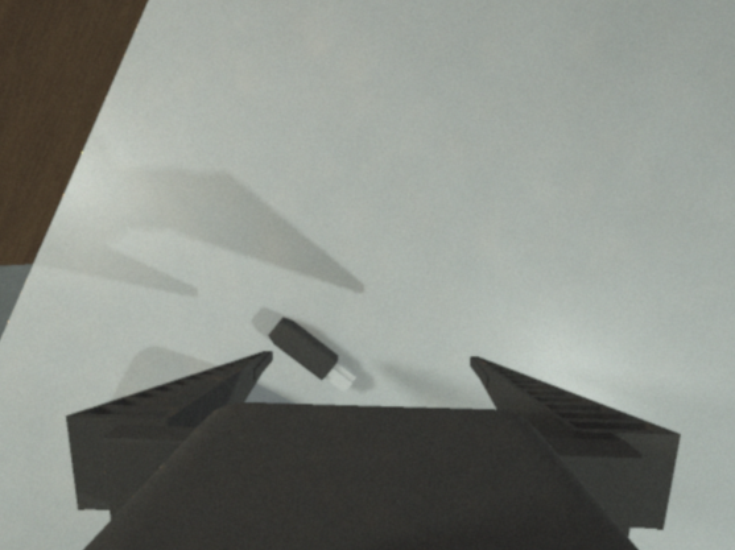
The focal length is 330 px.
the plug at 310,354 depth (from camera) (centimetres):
18.5
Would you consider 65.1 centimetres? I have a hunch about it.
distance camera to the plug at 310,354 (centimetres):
18.5
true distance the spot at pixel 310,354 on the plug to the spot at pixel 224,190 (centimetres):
10.5
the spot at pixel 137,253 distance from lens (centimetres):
18.9
